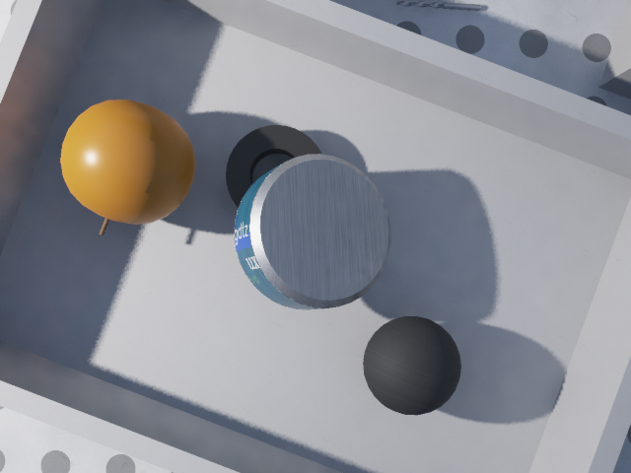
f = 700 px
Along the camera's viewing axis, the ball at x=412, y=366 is 0.381 metres out.
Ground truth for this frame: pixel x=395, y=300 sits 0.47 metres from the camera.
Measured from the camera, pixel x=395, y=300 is 0.47 metres away.
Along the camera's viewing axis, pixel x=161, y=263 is 0.469 metres out.
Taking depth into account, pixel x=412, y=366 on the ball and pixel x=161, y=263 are 0.181 metres apart.
